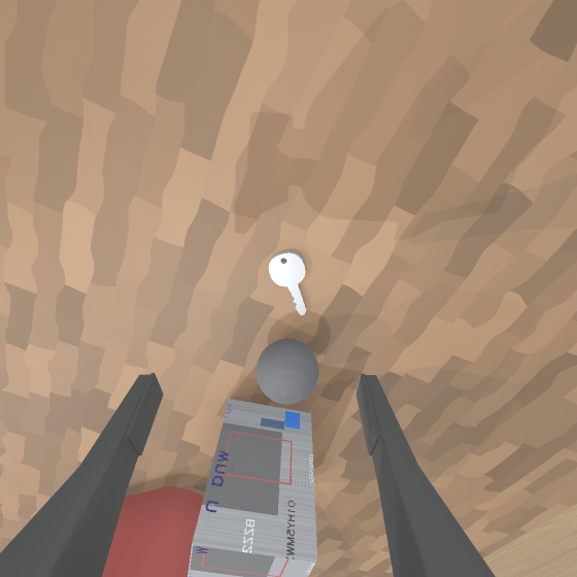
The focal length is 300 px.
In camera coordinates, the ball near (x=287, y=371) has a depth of 18.5 cm.
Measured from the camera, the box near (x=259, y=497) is 19 cm away.
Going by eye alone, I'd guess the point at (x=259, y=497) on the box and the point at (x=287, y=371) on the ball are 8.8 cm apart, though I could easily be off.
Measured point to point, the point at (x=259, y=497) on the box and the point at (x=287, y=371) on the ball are 8.2 cm apart.
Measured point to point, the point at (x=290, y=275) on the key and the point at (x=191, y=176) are 8.1 cm apart.
